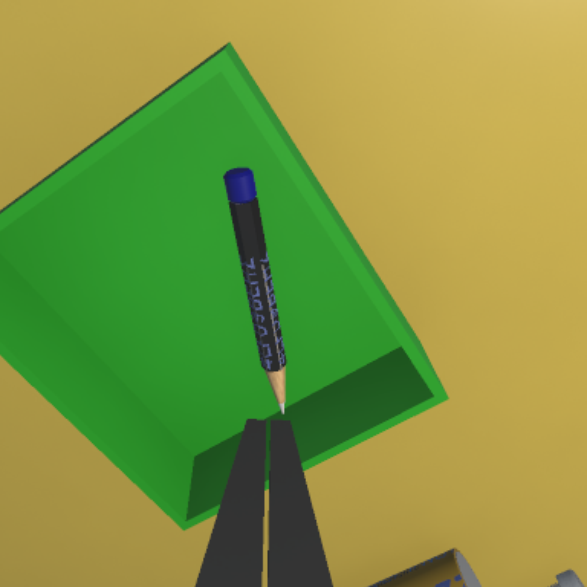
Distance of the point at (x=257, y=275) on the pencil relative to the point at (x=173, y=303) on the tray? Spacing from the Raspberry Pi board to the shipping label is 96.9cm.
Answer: 3.2cm.
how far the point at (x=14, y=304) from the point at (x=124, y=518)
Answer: 11.3cm.
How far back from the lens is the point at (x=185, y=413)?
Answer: 20.2cm.
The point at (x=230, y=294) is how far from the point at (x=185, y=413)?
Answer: 5.2cm.
